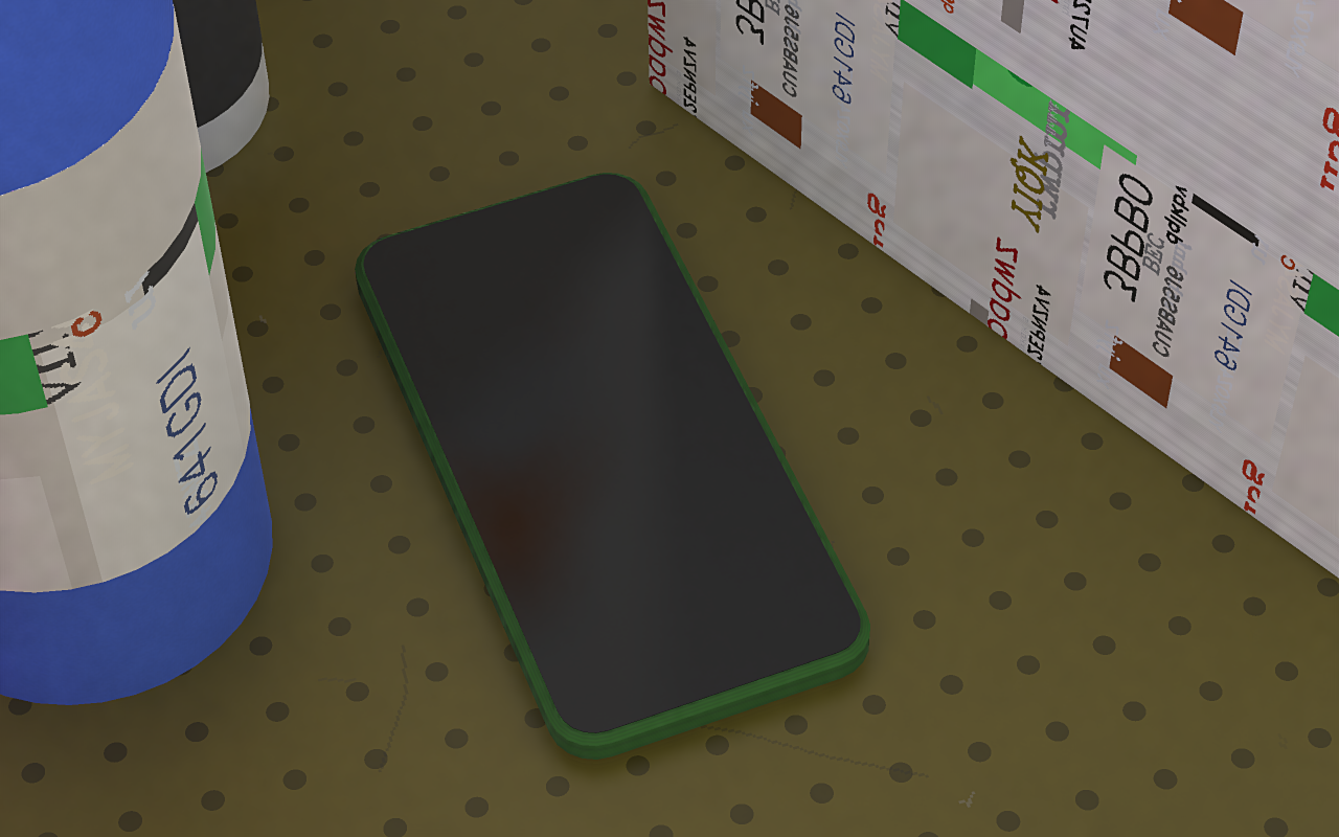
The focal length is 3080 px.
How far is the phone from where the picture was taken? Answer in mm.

641 mm

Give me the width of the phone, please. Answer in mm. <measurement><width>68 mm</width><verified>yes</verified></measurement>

68 mm

